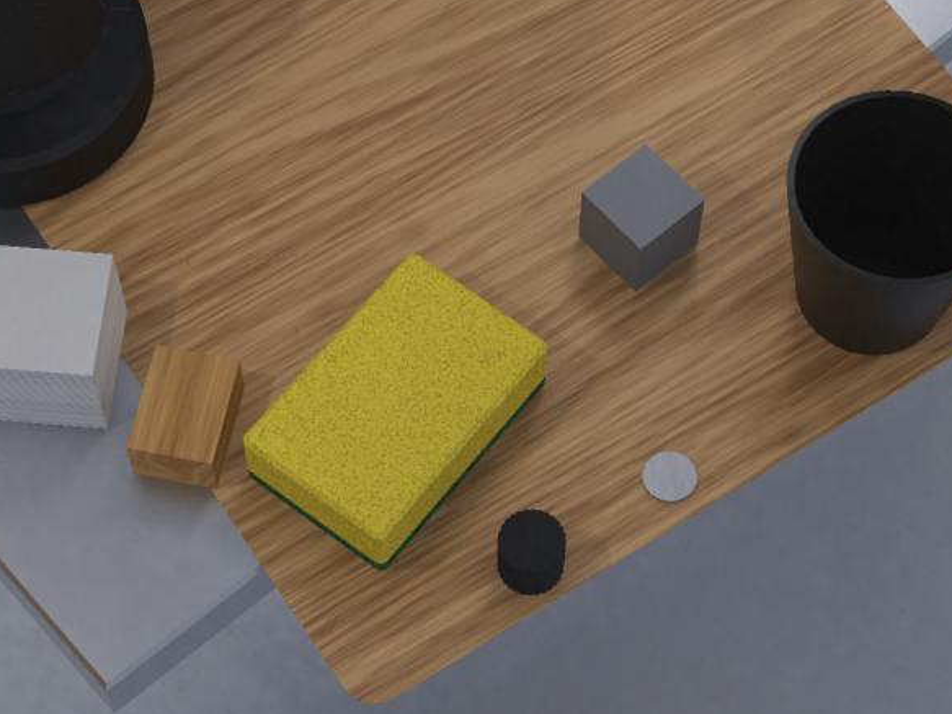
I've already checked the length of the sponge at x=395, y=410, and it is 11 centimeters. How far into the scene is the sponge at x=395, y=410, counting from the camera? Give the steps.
True span = 11.0 cm (from the question)
Edges: (303, 516), (486, 302)
Apparent span = √((486 - 303)² + (516 - 302)²) = 282 px
Focal length ≈ 2550 px
Distance from the camera = focal length × true span / apparent span = 2550 × 11.0 / 282 = 99.5 cm
